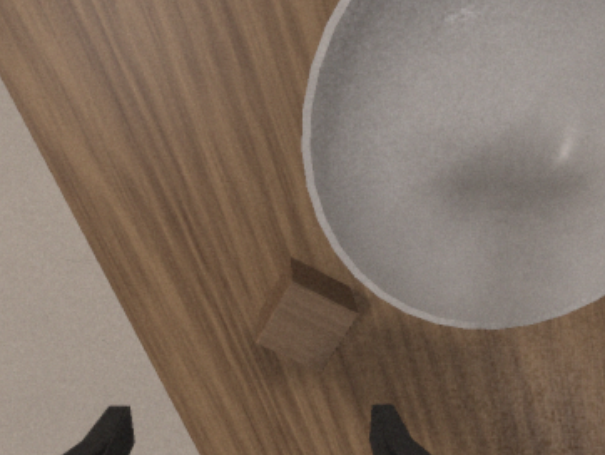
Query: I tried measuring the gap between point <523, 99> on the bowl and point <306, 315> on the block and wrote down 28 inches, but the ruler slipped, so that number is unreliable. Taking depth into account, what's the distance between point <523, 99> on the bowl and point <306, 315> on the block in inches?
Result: 5.4 inches
